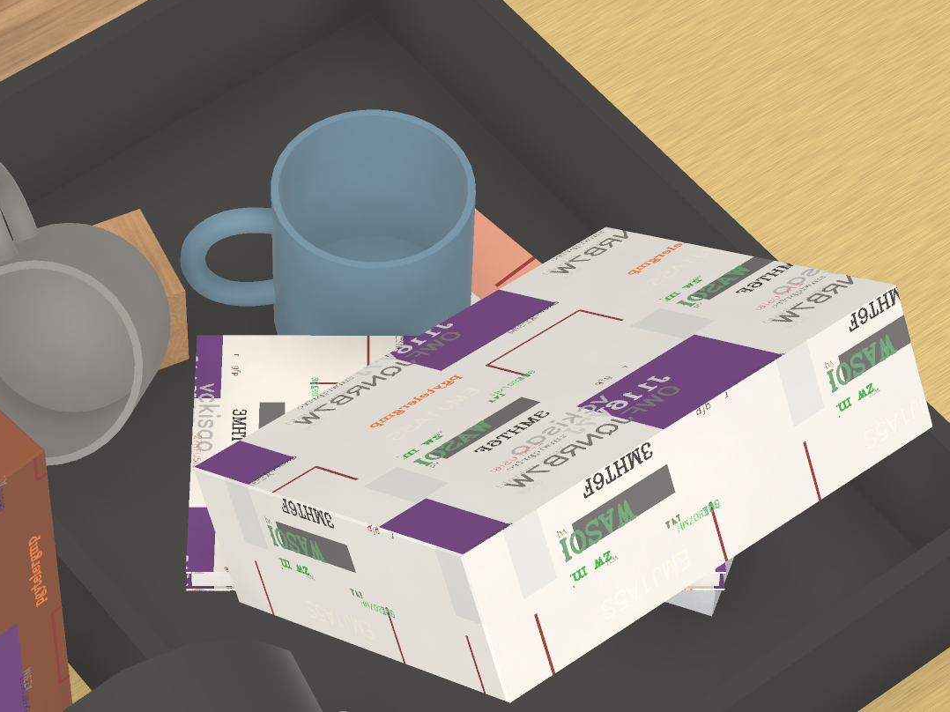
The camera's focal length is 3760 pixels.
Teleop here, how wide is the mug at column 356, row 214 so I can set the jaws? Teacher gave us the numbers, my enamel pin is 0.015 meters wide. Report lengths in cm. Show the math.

Depth ≈ 146.3 cm
Edge pixels: (201, 222), (473, 222)
Size in the image = 473 - 201 = 272 px
True size = depth × size in the image / focal length = 146.3 × 272 / 3760 = 10.6 cm
